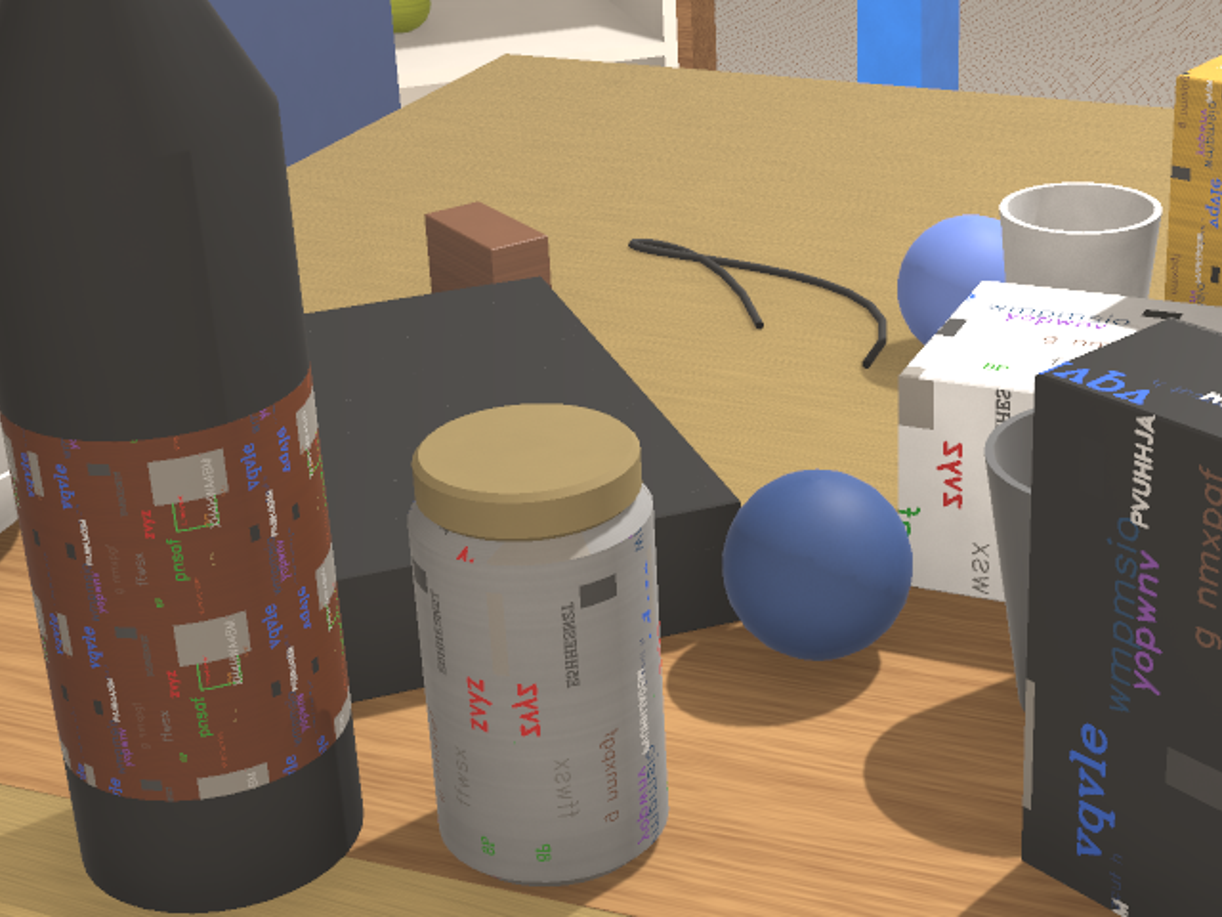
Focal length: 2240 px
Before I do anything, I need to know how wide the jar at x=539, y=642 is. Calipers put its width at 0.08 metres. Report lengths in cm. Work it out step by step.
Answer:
Physical span ≈ 8.0 cm (as stated)
There's nothing to calculate: the width is 8.0 cm.
